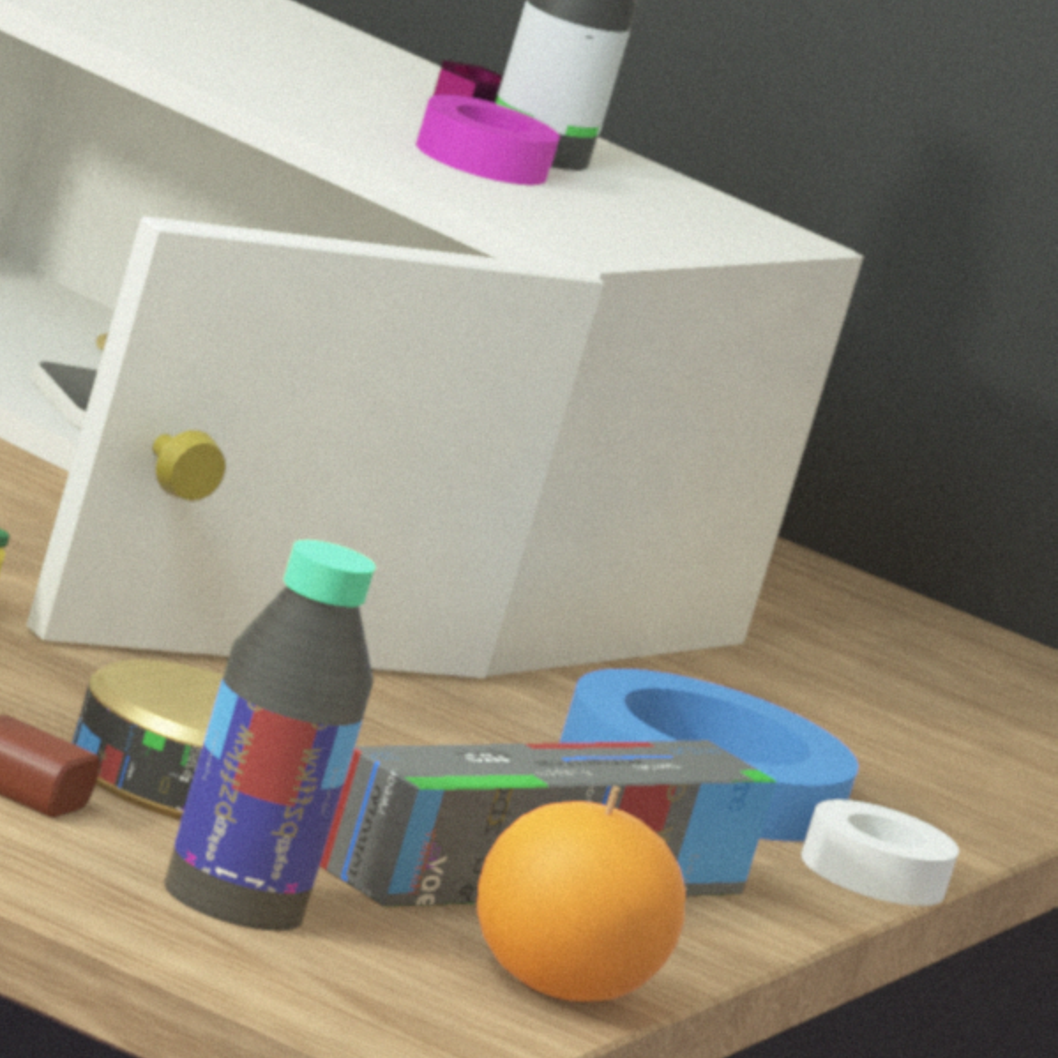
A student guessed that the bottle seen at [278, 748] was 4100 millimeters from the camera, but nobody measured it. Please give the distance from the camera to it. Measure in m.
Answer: 2.87 m
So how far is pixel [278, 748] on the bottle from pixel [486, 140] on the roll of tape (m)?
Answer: 0.51 m
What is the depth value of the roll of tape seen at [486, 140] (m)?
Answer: 3.31 m
